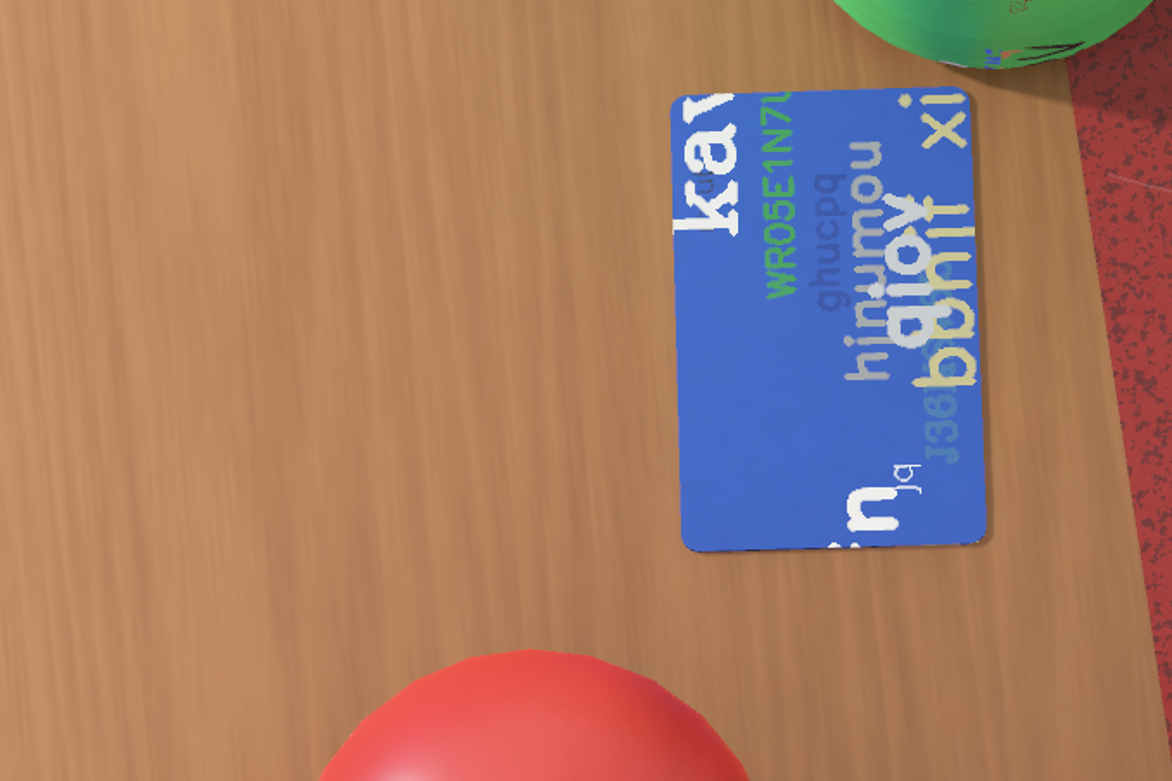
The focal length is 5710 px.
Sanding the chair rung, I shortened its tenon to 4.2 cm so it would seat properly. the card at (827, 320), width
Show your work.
Depth ~ 101.9 cm
Opposite edges: (676, 324), (977, 314)
Size in the image = sqrt((977 - 676)**2 + (324 - 314)**2) = 301 px
True size = depth * size in the image / focal length = 101.9 * 301 / 5710 = 5.4 cm
